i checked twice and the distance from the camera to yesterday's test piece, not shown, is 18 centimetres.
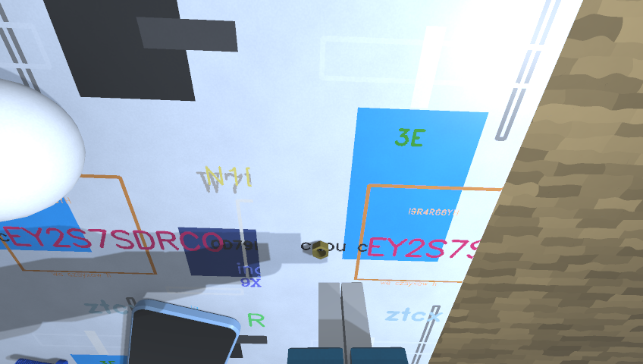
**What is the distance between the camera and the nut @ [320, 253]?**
Depth: 18.4 centimetres.

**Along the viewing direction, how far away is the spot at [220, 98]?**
13.6 centimetres from the camera.

